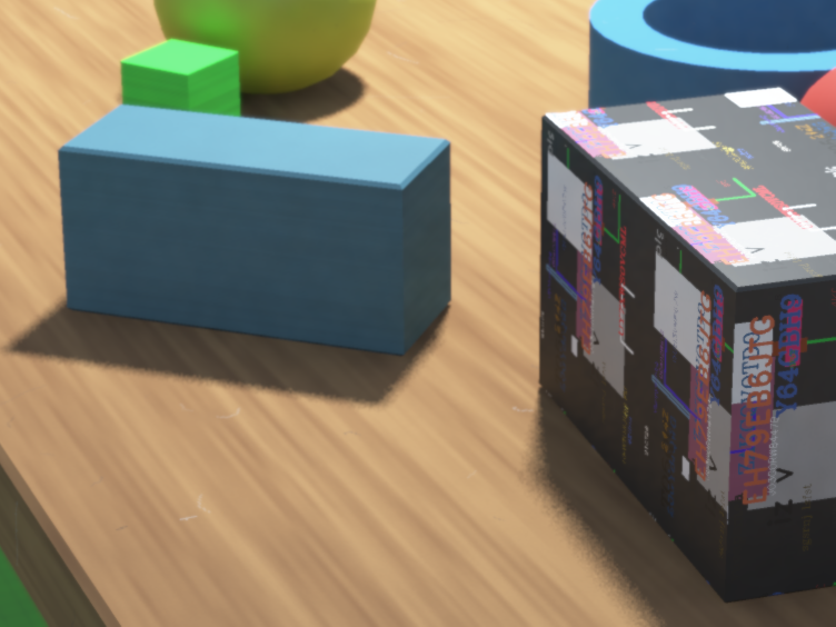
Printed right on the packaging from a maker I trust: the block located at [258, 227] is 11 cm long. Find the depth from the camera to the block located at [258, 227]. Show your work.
Physical span = 11.0 cm (given)
Opposite edges: (62, 209), (451, 250)
Span in pixels = √((451 - 62)² + (250 - 209)²) = 391 px
Focal length ≈ 2600 px
Depth = focal length × physical span / span in pixels = 2600 × 11.0 / 391 = 73.1 cm
